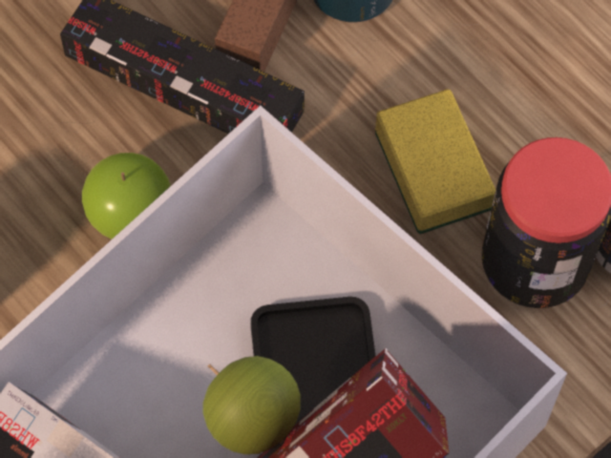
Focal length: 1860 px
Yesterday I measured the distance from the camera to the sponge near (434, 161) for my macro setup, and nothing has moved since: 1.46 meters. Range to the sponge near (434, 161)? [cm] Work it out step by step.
Distance from the camera = 146.0 cm (from the question)
No estimate is needed, so the answer is 146.0 cm.
